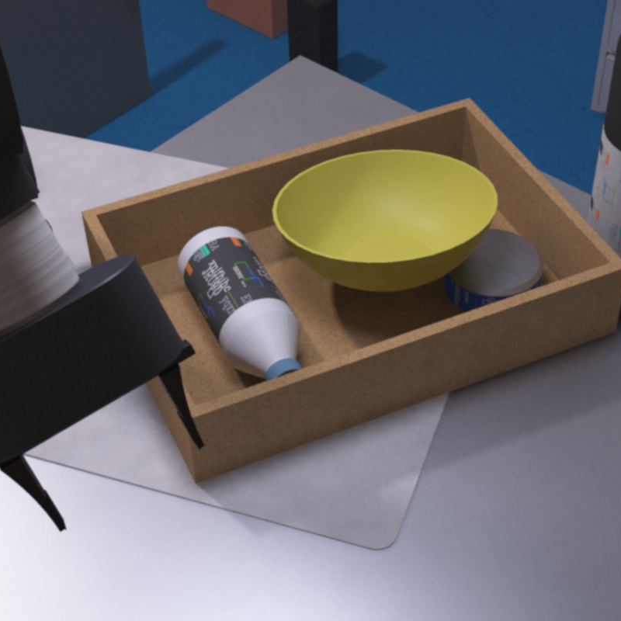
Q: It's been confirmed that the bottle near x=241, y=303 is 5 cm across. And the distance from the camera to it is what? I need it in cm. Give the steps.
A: Real size ≈ 5.0 cm (from the question)
Endpoints: (208, 325), (275, 286)
Size in pixels = √((275 - 208)² + (325 - 286)²) = 78 px
Focal length ≈ 1300 px
Distance from the camera = focal length × real size / size in pixels = 1300 × 5.0 / 78 = 83.3 cm
